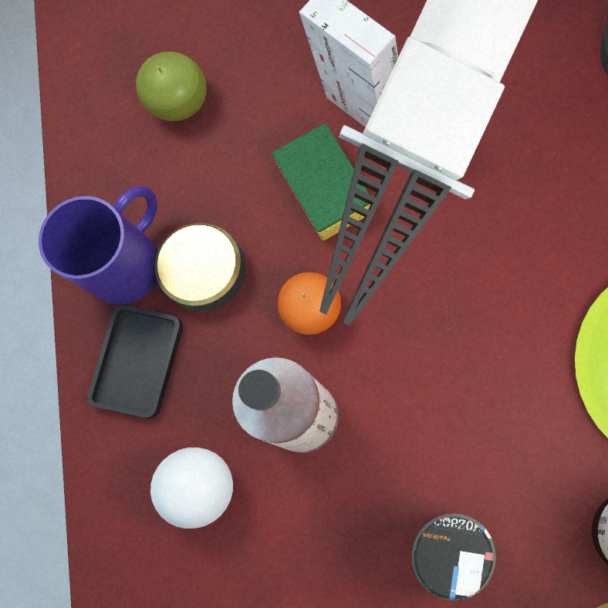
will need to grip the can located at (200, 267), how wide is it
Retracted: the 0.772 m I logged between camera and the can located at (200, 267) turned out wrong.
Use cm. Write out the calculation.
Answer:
Depth ≈ 89.0 cm
Opposite edges: (168, 235), (232, 299)
Size in pixels = √((232 − 168)² + (299 − 235)²) = 91 px
Focal length ≈ 900 px
True size = depth × size in pixels ÷ focal length = 89.0 × 91 ÷ 900 = 9.0 cm
